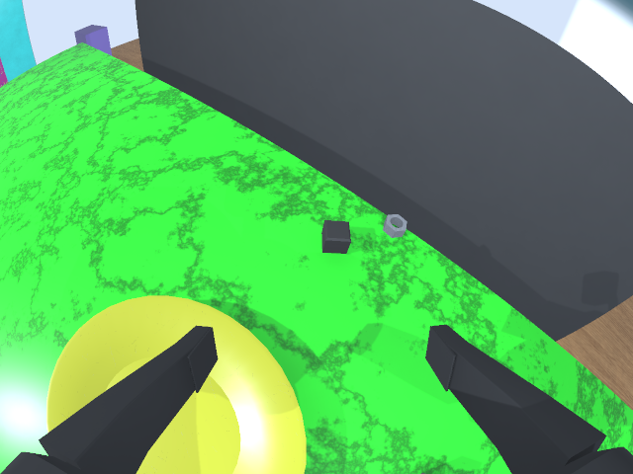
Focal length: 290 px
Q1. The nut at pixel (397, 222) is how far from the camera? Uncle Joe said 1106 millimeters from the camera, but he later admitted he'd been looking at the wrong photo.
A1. roughly 260 millimeters

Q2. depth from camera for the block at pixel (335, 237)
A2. roughly 219 millimeters

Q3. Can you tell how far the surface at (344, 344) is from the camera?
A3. roughly 190 millimeters

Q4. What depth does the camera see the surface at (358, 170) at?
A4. roughly 593 millimeters

